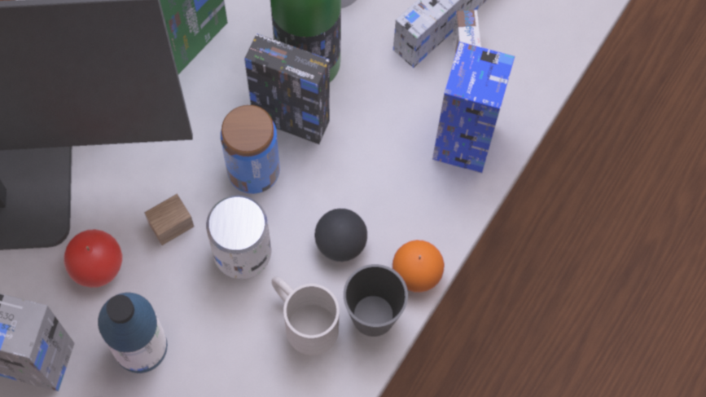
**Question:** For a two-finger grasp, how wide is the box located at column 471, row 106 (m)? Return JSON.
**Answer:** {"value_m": 0.07}

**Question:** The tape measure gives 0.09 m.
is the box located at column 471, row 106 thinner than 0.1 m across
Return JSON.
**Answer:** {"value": true}

